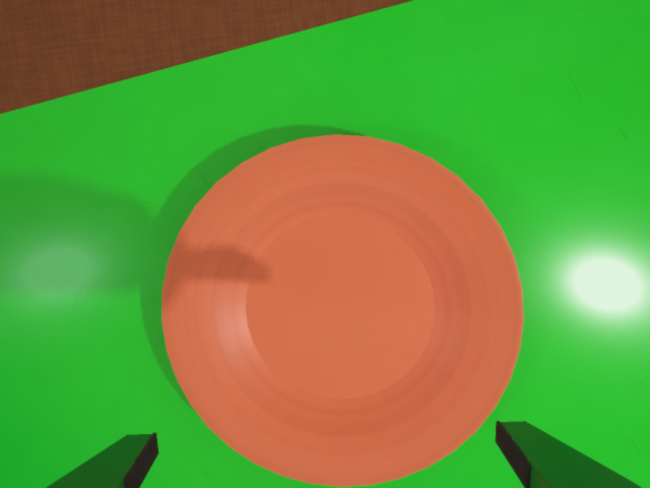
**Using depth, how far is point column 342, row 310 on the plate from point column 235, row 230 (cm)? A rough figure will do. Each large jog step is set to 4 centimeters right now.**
Looks like 7 centimeters.

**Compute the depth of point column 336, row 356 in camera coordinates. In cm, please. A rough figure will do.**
23 centimeters, roughly.

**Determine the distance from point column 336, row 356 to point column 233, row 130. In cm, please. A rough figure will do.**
Around 13 centimeters.

